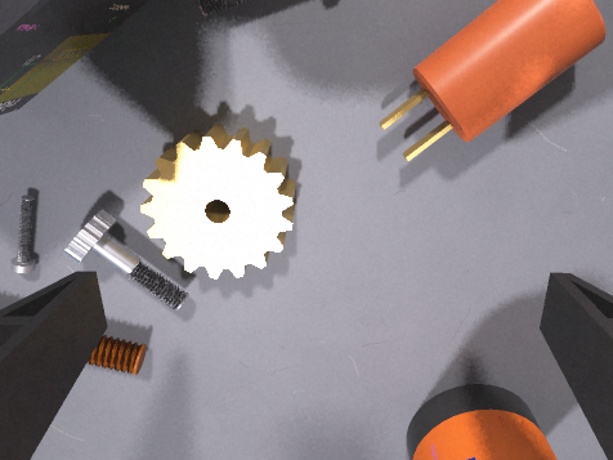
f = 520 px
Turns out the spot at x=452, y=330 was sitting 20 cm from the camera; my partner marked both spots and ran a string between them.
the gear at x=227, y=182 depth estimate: 16 cm.
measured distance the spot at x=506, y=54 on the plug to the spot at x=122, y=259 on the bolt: 13 cm.
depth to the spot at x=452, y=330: 20 cm.
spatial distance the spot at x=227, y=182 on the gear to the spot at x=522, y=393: 15 cm.
